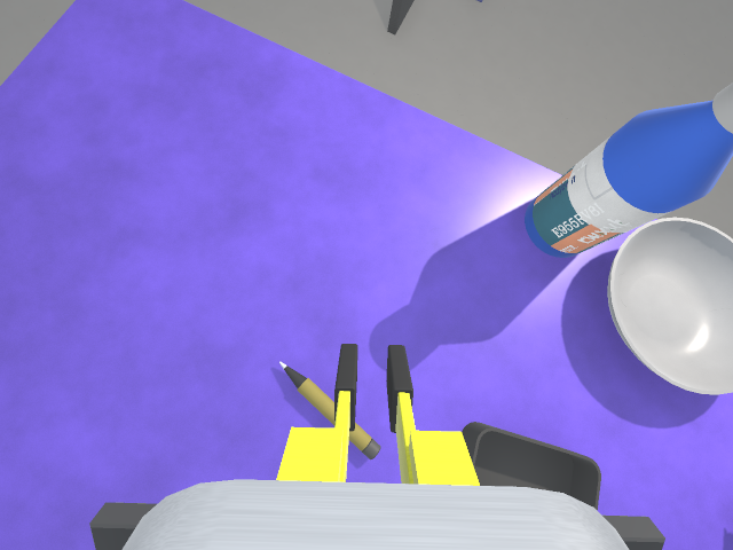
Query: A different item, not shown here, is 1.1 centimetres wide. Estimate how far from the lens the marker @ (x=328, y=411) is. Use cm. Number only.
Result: 29.8
